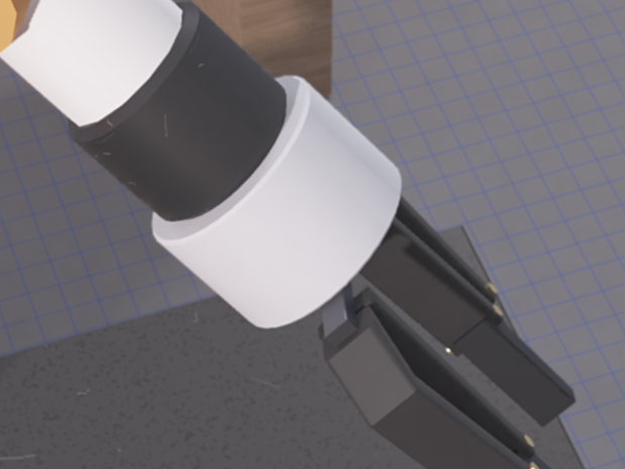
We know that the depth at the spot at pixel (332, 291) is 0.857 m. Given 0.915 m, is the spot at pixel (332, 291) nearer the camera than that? yes
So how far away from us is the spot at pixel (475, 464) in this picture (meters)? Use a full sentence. The camera sees the spot at pixel (475, 464) at a depth of 0.859 m.
